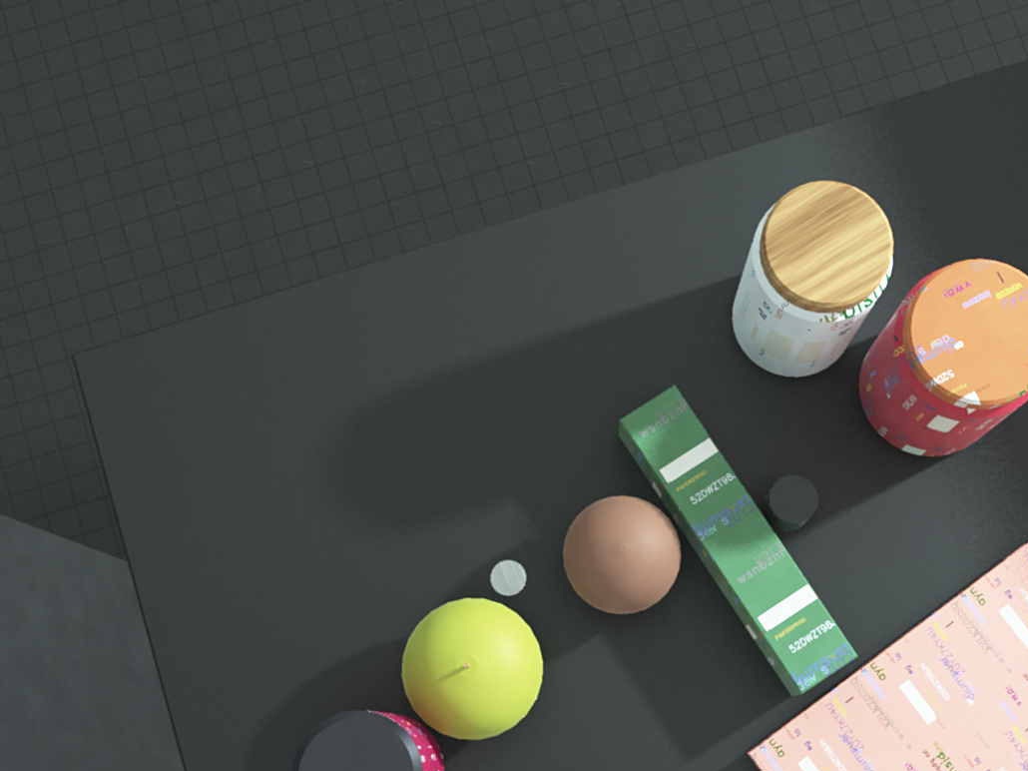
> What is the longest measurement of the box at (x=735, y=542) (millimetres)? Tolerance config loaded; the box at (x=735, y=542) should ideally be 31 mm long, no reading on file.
182 mm
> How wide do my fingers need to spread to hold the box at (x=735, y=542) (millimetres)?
41 mm
